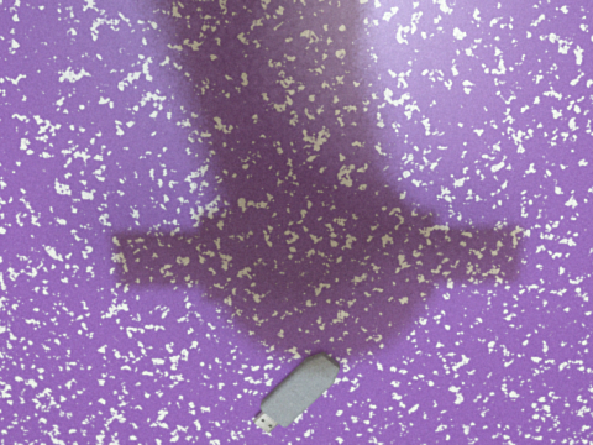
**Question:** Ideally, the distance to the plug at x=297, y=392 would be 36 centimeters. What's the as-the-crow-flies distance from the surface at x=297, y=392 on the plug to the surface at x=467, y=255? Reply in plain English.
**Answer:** Somewhere around 8 centimeters.

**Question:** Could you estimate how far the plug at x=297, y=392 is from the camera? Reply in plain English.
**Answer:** Its depth is about 27.6 centimeters.

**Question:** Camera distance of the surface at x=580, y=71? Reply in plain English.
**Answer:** 23.5 centimeters, roughly.

